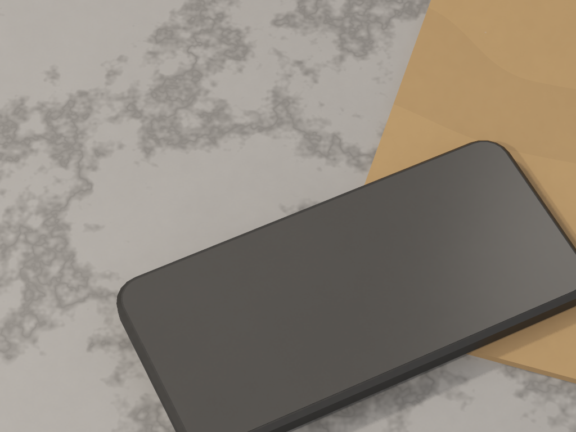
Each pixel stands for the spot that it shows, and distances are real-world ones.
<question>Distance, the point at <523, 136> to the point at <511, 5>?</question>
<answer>5.9 centimetres</answer>
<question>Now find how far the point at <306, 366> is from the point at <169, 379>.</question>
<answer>4.2 centimetres</answer>
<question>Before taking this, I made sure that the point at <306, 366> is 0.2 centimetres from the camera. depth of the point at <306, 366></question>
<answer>About 52.5 centimetres, going by the photo. Is 0.2 centimetres a typo?</answer>
